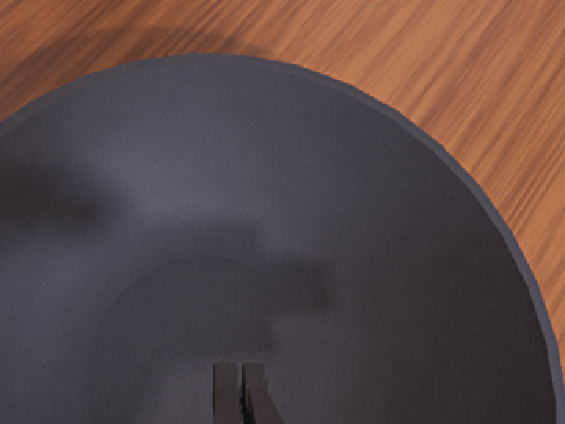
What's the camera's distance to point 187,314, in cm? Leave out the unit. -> 17.7
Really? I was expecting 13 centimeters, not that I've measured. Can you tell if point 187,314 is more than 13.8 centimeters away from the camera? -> Yes.
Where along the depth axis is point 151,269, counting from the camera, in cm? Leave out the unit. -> 17.7
